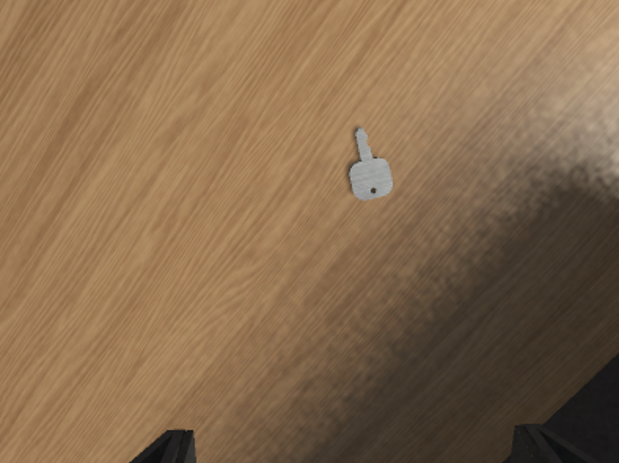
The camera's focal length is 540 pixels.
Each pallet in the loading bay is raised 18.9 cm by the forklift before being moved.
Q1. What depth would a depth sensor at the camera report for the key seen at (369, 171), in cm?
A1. 35

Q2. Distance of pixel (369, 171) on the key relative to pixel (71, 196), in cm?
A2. 19.5

